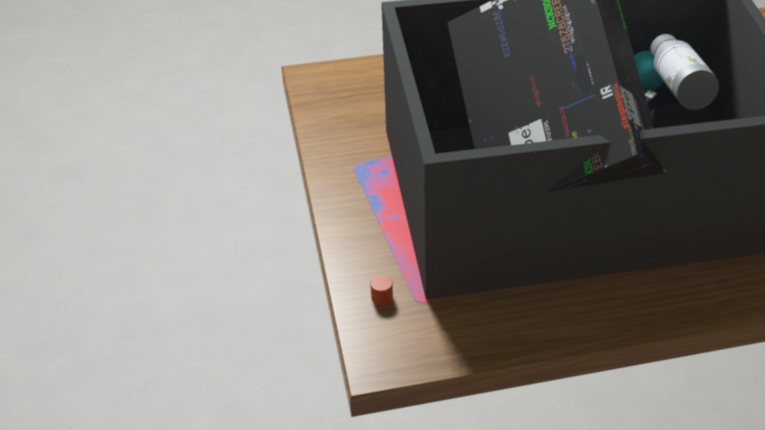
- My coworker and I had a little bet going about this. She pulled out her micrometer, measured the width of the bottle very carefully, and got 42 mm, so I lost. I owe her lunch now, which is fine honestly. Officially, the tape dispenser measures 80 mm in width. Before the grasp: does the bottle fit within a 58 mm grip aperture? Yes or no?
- Yes.
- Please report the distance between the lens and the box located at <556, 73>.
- Roughly 1099 mm.
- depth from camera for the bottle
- Roughly 1170 mm.
